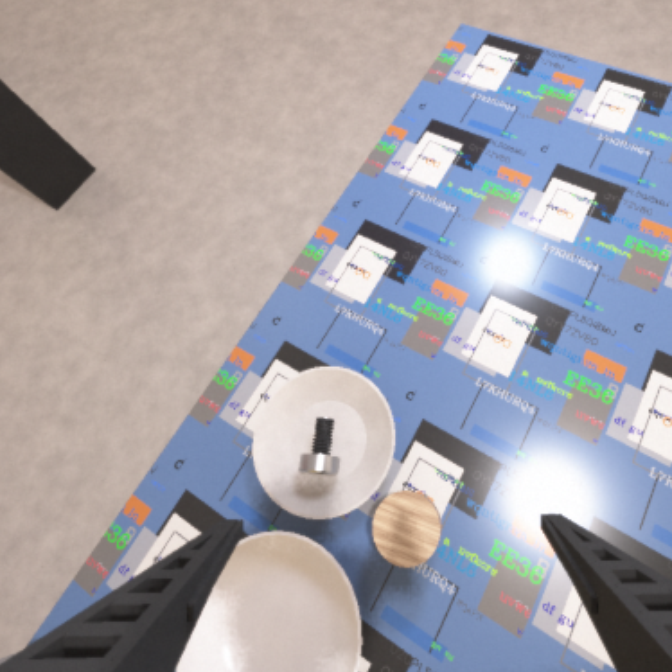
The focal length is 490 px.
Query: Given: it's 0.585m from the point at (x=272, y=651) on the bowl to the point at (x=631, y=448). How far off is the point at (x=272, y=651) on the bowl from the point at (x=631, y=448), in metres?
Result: Straight line: 0.585m.
